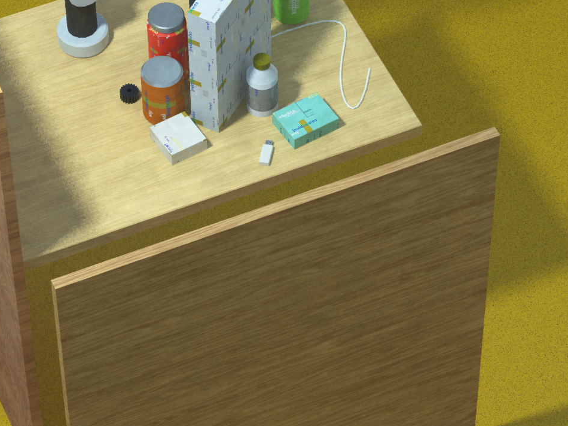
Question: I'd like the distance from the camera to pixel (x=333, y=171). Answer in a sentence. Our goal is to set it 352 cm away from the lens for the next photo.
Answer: I'd say 571 cm.

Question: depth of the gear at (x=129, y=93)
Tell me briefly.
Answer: 495 cm from the camera.

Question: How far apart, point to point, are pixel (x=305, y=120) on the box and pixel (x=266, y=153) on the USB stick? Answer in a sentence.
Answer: The distance is about 9 cm.

